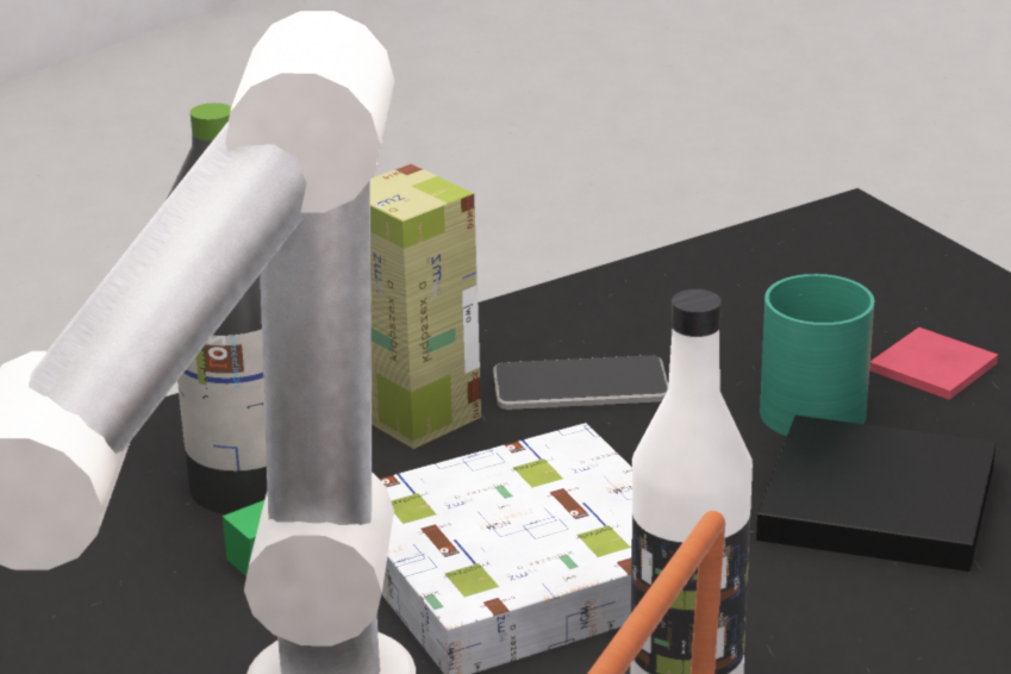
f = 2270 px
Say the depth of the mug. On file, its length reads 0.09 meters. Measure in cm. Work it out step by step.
Physical size = 9.0 cm, as given
Edges: (814, 417), (820, 274)
Size in the image = sqrt((820 - 814)^2 + (417 - 274)^2) = 143 px
Distance from the camera = focal length * physical size / size in the image = 2270 * 9.0 / 143 = 142.9 cm
